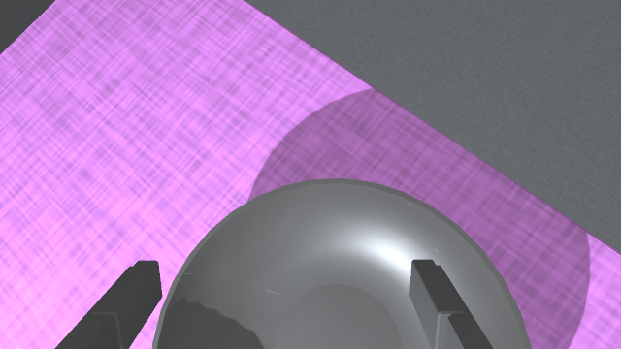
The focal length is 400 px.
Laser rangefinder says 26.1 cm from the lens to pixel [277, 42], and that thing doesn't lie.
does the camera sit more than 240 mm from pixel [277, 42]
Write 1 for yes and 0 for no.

1

